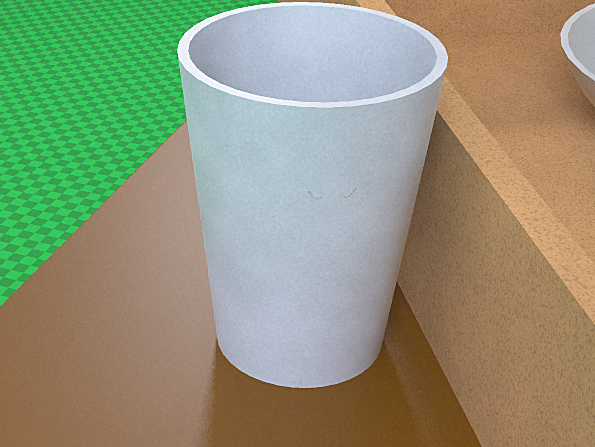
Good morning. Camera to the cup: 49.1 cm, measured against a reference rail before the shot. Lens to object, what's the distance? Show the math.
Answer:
Distance from the camera ≈ 49.1 cm, as given
So the depth is 49.1 cm.
